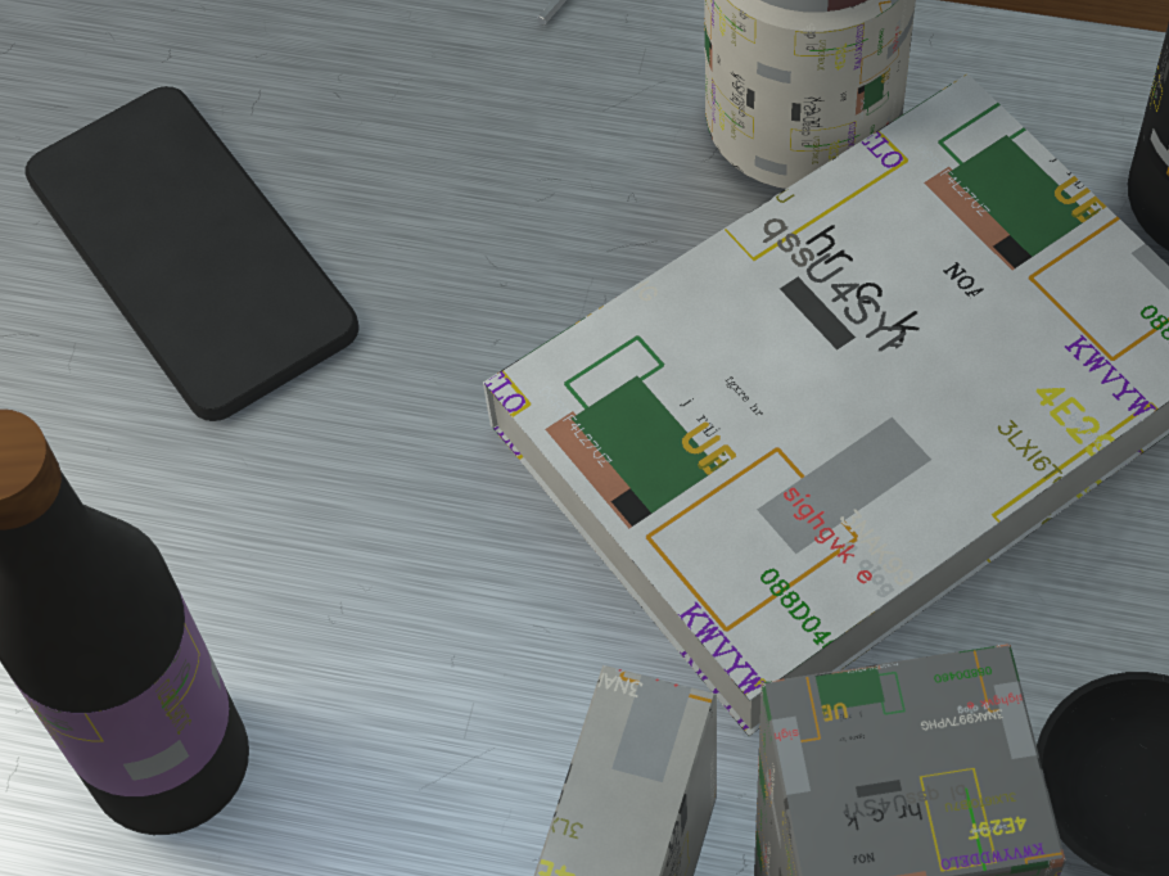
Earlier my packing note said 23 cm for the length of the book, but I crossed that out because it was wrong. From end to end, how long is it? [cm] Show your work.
Depth ≈ 88.8 cm
Endpoints: (606, 566), (1106, 207)
Apparent size = √((1106 − 606)² + (566 − 207)²) = 616 px
Focal length ≈ 2260 px
Real size = depth × apparent size / focal length = 88.8 × 616 / 2260 = 24.2 cm
